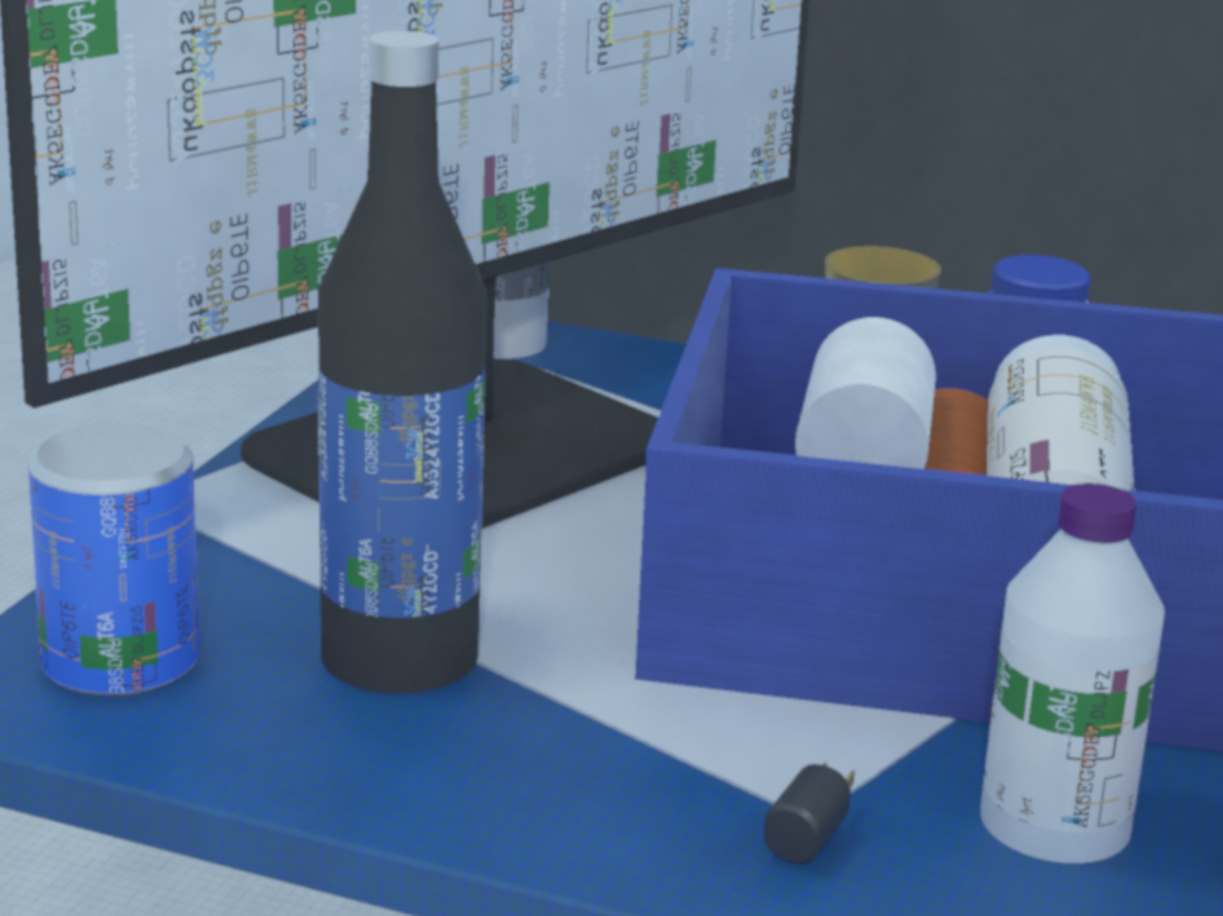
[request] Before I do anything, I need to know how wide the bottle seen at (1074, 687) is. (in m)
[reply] 0.062 m
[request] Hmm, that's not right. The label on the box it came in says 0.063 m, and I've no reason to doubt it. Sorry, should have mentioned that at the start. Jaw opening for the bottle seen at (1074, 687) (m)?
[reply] 0.063 m
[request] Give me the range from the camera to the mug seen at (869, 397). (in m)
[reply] 1.102 m
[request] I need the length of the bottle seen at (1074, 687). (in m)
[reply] 0.163 m
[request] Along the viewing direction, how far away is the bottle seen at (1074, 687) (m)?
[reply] 0.91 m
